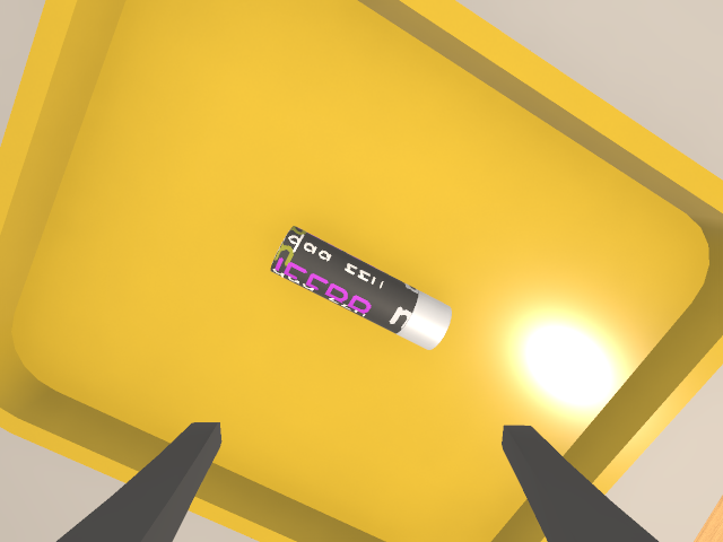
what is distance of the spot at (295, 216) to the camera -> 143 millimetres
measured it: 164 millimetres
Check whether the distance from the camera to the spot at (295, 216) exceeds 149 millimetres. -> yes
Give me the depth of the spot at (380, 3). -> 135 millimetres
